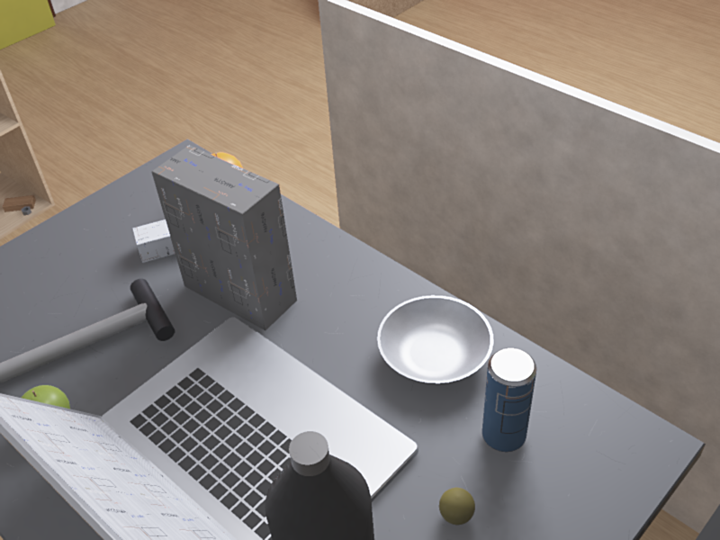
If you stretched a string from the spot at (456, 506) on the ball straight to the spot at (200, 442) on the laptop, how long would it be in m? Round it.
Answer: 0.32 m
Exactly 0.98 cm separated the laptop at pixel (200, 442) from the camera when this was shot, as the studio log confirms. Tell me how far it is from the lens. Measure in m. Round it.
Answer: Roughly 0.98 m. The 0.98 cm figure must have the wrong number or unit.
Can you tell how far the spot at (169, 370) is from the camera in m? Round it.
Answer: 1.07 m
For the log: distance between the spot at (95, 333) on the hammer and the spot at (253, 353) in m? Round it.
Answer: 0.22 m
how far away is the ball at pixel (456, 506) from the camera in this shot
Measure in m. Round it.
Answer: 0.88 m
